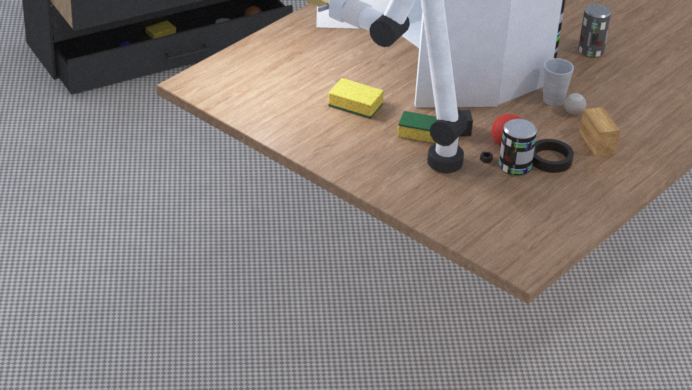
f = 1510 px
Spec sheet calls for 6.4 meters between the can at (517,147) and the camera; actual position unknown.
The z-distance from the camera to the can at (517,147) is 3.3 meters.
